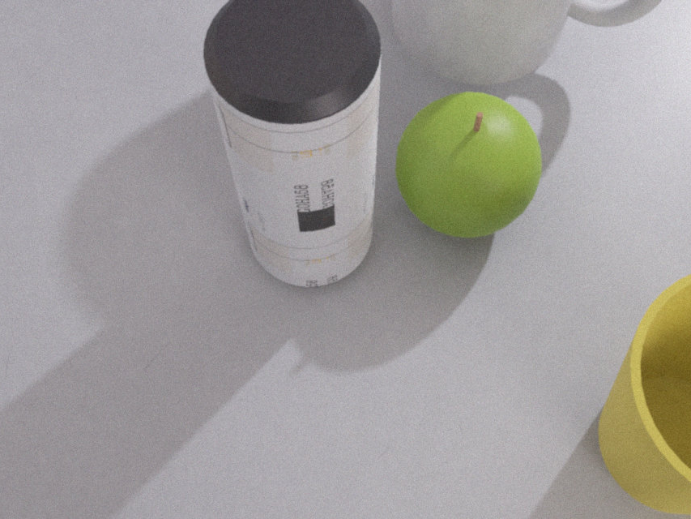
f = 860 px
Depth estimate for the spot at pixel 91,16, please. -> Approximately 42.3 cm.
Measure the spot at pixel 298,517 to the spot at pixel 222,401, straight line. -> Approximately 5.5 cm.
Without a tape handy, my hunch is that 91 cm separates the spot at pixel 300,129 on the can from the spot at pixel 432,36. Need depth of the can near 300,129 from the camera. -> Approximately 24.8 cm.
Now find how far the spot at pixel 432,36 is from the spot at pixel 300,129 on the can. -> Approximately 16.1 cm.
